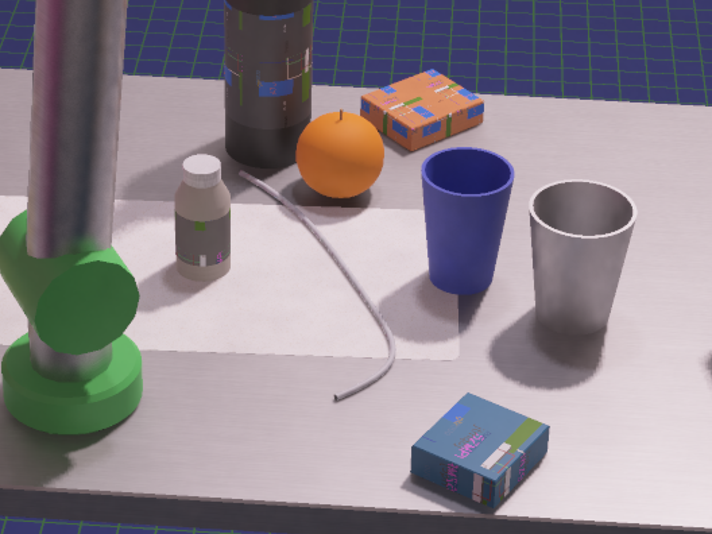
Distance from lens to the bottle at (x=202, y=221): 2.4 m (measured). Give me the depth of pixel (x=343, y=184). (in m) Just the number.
2.5
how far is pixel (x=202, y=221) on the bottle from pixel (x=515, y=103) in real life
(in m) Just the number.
0.5
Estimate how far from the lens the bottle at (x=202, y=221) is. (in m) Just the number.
2.4
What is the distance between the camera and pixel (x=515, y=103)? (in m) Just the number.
2.8
